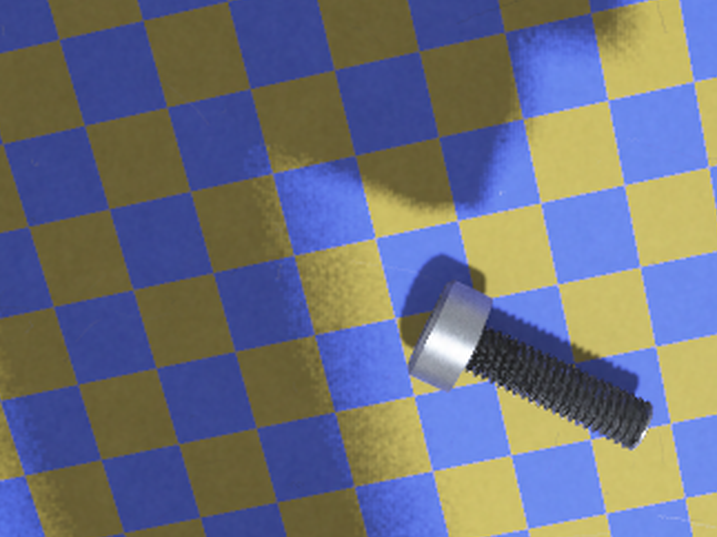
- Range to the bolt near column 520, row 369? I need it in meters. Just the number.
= 0.212
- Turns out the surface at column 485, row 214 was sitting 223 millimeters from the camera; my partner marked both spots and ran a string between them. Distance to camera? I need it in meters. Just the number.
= 0.223
